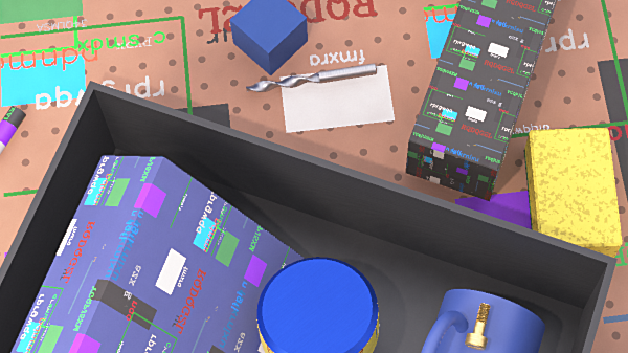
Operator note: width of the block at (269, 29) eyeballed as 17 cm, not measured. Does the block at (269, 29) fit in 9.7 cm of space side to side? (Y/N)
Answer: Y
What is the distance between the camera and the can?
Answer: 102.4 cm
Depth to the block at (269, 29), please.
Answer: 119 cm
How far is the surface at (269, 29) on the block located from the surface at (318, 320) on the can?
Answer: 26.3 cm
